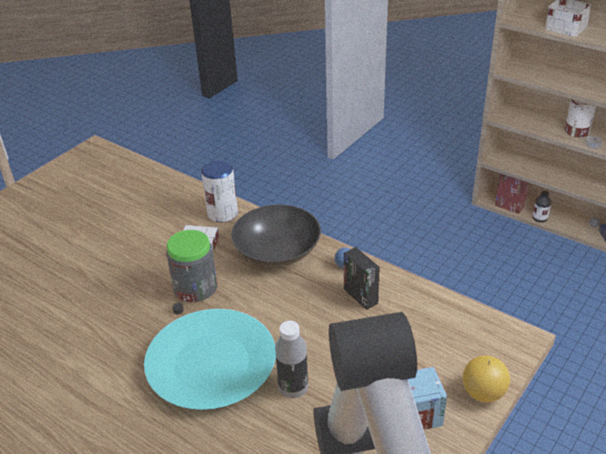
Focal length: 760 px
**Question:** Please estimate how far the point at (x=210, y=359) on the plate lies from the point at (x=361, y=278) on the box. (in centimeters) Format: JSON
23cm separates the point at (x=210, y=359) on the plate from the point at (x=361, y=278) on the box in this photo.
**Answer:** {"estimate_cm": 23}

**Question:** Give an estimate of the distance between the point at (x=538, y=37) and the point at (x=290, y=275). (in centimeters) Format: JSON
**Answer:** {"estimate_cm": 125.6}

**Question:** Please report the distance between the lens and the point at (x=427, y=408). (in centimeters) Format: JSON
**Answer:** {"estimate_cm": 87.9}

